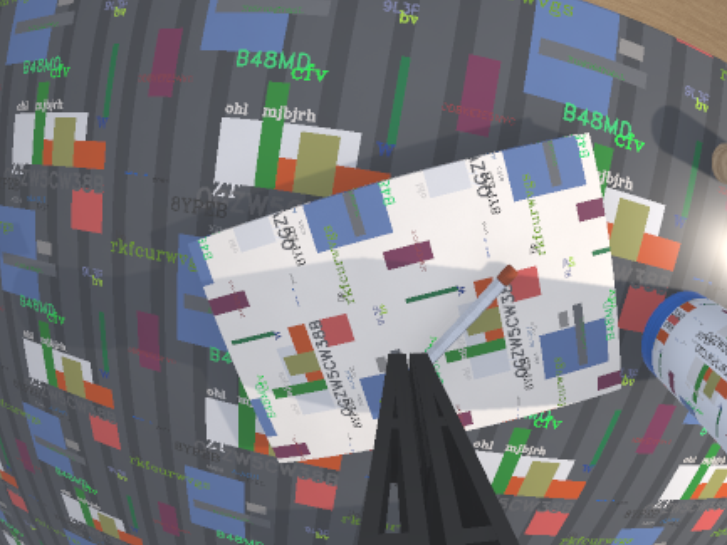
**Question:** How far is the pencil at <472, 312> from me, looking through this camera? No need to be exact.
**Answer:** 21 cm

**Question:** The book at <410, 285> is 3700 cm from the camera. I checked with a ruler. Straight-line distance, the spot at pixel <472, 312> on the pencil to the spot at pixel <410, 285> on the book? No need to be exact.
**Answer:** 3 cm

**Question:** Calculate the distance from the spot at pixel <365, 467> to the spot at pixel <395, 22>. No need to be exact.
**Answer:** 27 cm

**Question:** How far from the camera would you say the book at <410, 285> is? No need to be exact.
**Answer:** It looks closer to 22 cm, so I'd double-check that 3700 cm.

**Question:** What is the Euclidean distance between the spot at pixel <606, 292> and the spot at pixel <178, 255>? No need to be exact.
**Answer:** 24 cm

